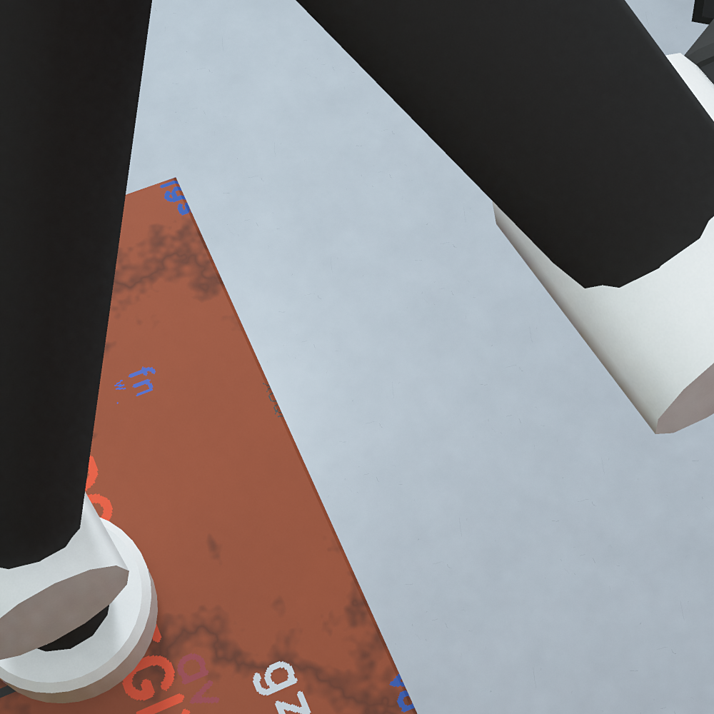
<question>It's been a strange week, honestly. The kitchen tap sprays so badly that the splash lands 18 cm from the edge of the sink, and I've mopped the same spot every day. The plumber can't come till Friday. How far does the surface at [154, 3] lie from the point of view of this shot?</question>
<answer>~189.1 cm</answer>
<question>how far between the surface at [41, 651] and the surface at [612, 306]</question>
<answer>~38.5 cm</answer>
